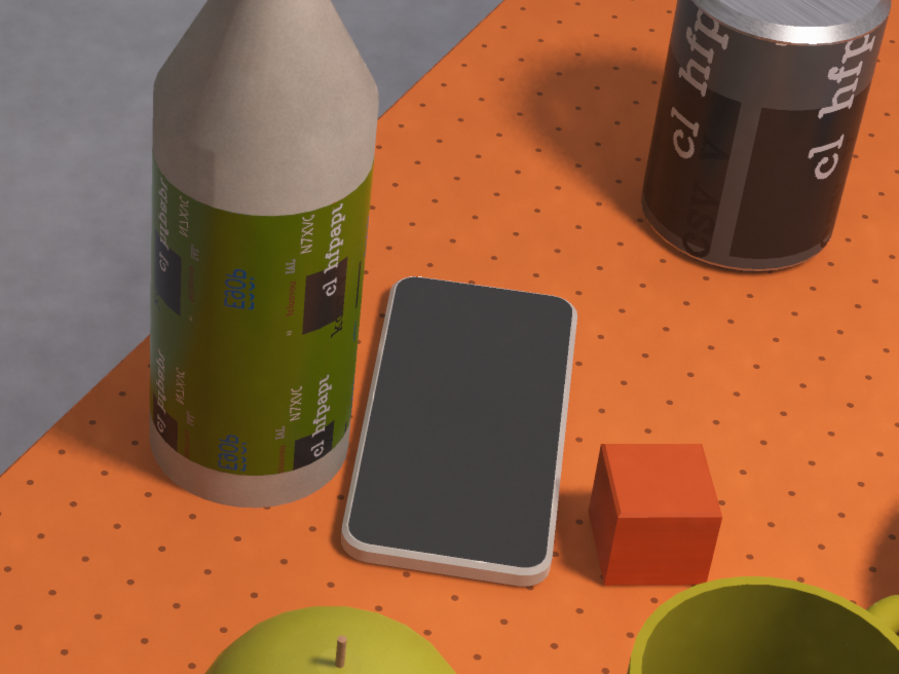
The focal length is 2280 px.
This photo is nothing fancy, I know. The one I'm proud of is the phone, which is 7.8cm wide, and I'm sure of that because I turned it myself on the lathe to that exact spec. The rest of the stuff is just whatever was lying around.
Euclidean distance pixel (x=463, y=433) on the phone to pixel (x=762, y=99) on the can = 18.6cm.
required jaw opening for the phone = 7.8cm.
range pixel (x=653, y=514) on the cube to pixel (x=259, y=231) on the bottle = 17.8cm.
